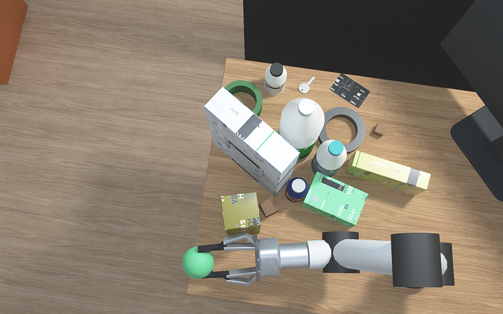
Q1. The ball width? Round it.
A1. 6 centimetres

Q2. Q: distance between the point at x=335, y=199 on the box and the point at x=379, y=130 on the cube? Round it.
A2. 22 centimetres

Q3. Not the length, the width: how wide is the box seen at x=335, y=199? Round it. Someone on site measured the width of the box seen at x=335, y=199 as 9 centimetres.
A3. 9 centimetres

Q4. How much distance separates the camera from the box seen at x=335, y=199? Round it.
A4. 128 centimetres

